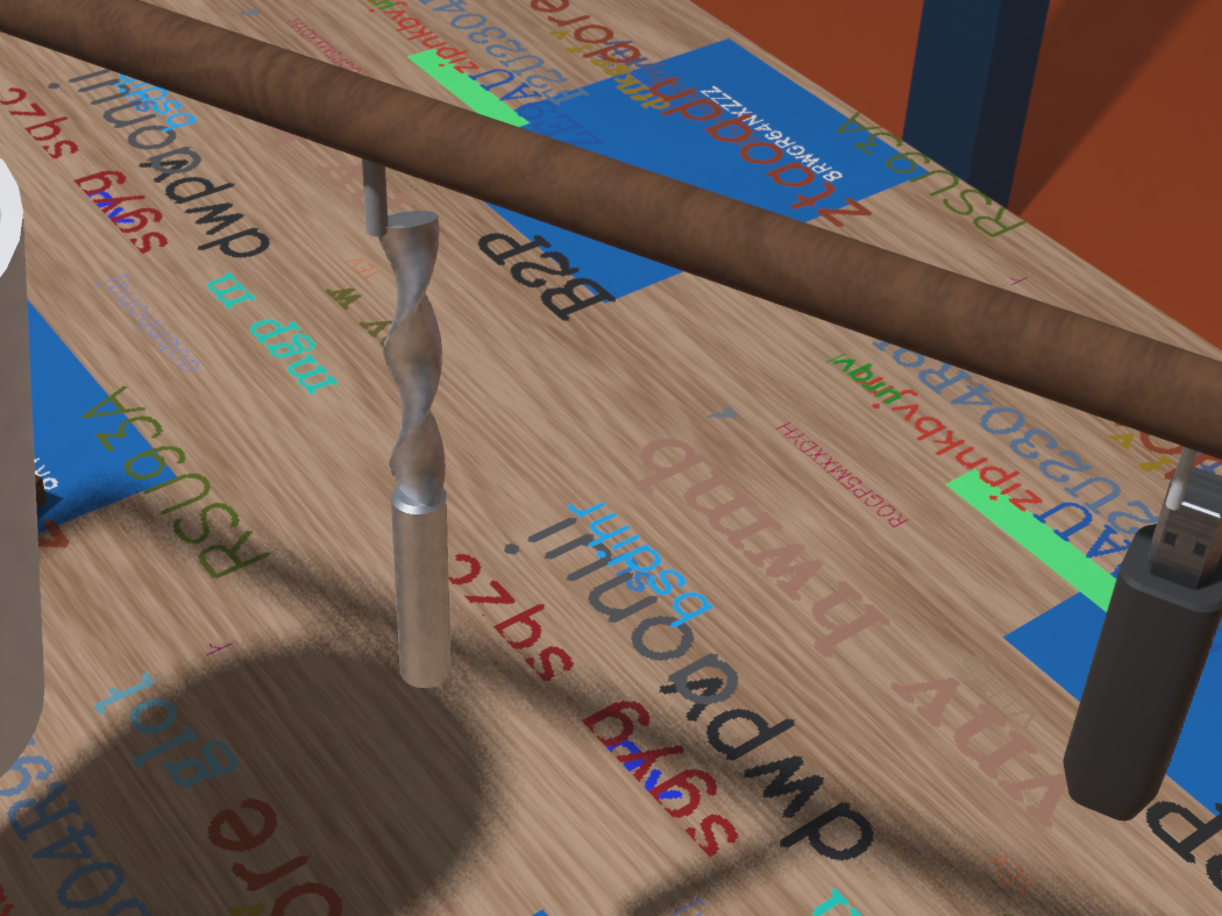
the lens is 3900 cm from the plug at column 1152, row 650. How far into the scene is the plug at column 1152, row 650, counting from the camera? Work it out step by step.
3900 cm can't be right, so I'll go by the picture.
Physical size ≈ 1.3 cm
Edges: (1103, 624), (1205, 660)
Size in the image = √((1205 - 1103)² + (660 - 624)²) = 108 px
Focal length ≈ 1900 px
Distance from the camera = focal length × physical size / size in the image = 1900 × 1.3 / 108 = 22.9 cm
